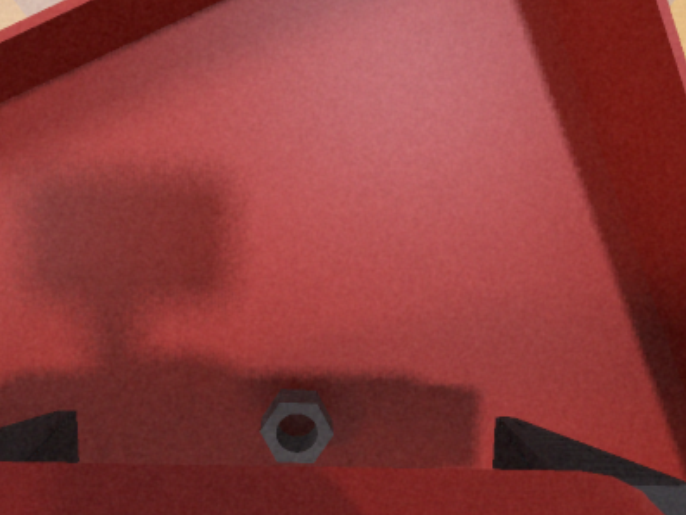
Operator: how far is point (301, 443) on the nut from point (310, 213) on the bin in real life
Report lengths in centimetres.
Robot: about 7.1 centimeters
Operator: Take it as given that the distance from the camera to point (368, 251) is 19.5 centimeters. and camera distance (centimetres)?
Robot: 19.5 centimeters
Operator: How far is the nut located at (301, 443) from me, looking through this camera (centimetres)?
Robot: about 20.1 centimeters
